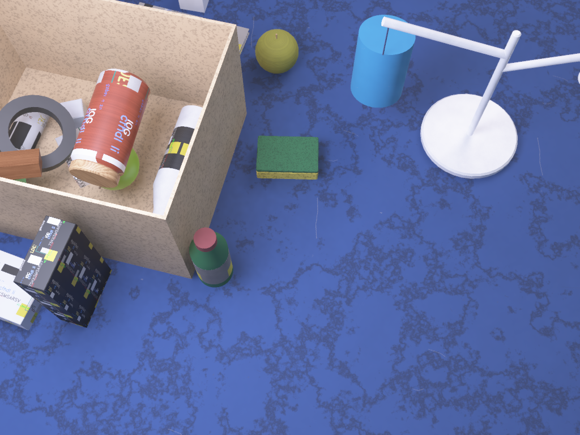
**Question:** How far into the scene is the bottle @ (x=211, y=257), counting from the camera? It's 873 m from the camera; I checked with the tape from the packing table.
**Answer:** That 873 m doesn't fit this picture. I'd estimate 873 mm.

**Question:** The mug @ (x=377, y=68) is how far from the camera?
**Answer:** 914 mm.

